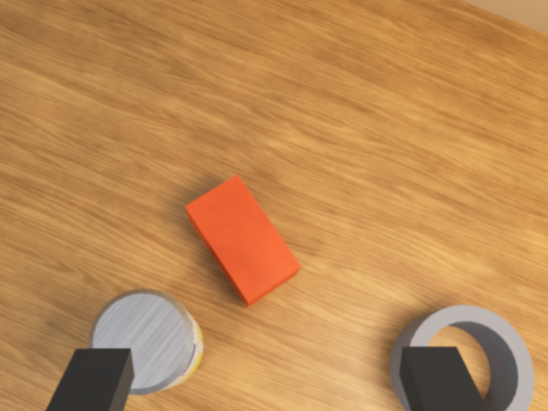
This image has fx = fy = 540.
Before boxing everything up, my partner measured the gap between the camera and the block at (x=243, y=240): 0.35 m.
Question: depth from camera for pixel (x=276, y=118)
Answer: Approximately 0.41 m.

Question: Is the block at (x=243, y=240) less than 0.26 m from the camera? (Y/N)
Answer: N.

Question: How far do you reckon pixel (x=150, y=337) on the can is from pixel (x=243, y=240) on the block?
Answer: Approximately 0.1 m.

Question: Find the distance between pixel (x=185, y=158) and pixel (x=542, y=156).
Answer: Approximately 0.28 m.

